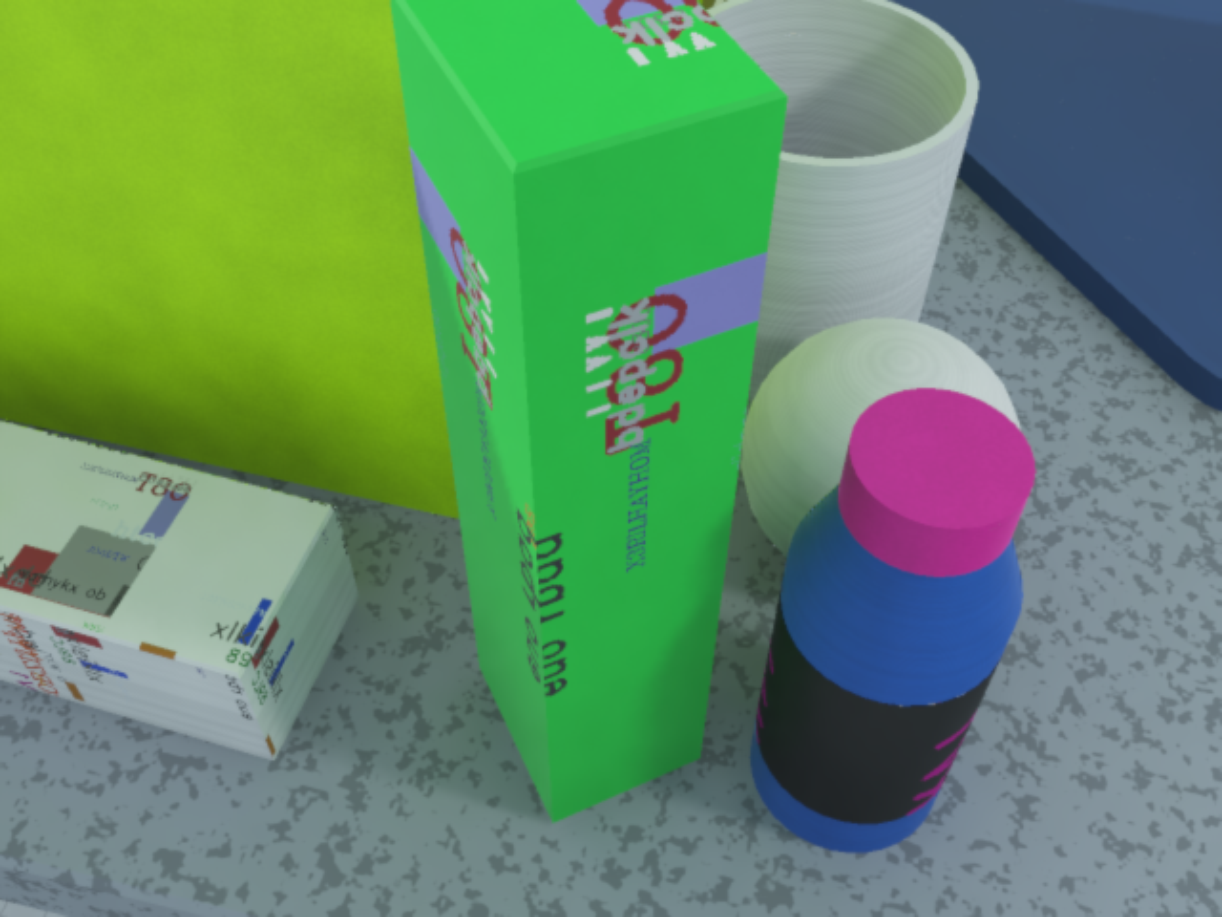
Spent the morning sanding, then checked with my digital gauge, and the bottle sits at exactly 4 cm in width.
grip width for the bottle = 4 cm
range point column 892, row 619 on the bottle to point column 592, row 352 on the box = 8 cm
